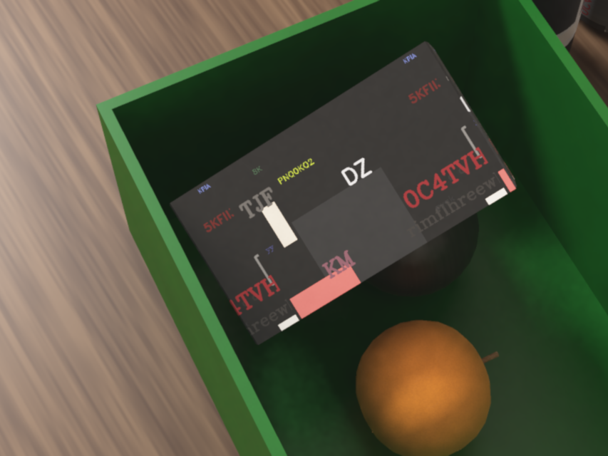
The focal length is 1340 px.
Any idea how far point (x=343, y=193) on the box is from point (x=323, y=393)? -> roughly 13 centimetres
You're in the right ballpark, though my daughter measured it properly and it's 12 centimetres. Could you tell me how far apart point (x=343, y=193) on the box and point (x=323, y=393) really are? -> 12 centimetres
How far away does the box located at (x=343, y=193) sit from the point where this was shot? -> roughly 51 centimetres
